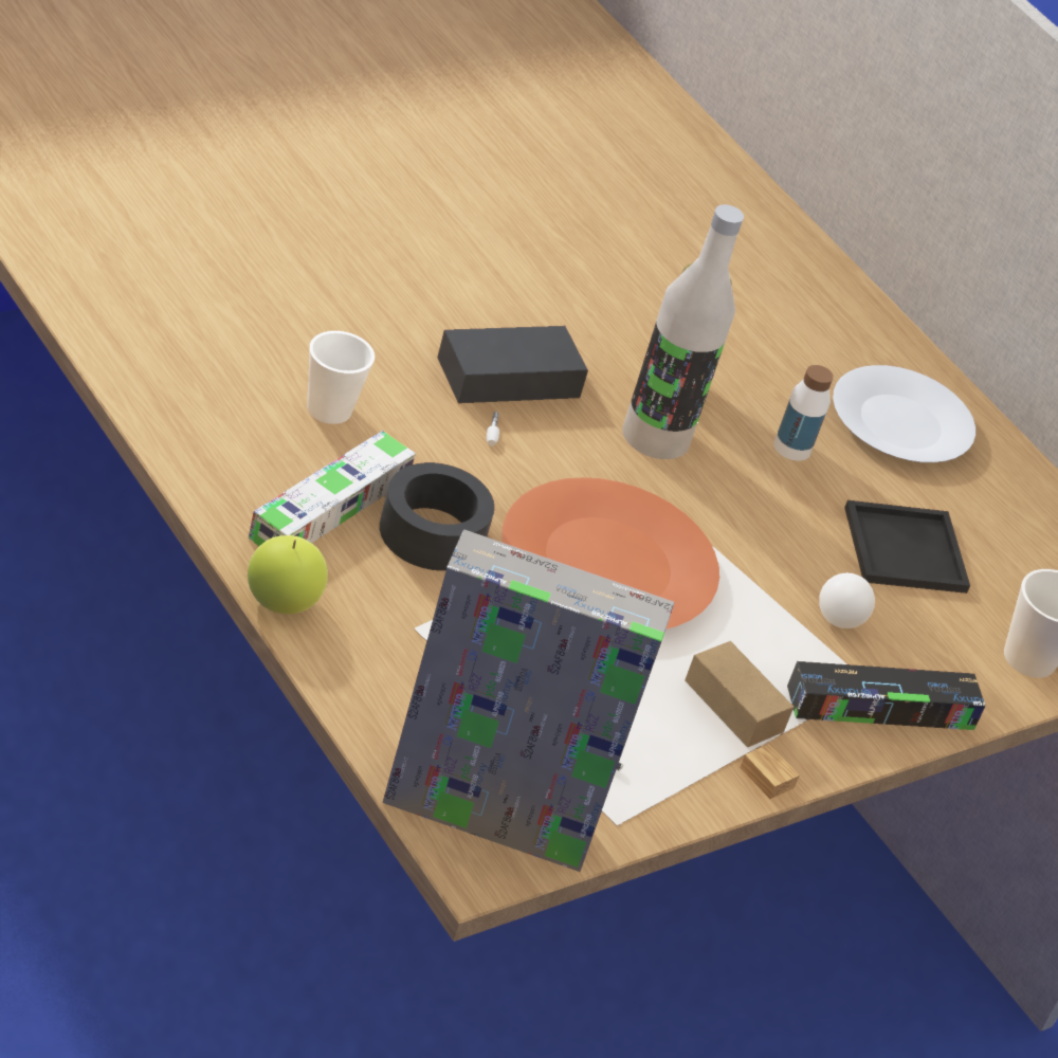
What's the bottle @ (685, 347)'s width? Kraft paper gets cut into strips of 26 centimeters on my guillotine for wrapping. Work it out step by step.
Depth: about 285.1 cm
Opposite edges: (657, 320), (723, 342)
Apparent size = sqrt((723 - 657)^2 + (342 - 320)^2) = 70 px
Focal length: about 2730 px
Real size = depth * apparent size / focal length = 285.1 * 70 / 2730 = 7.3 cm
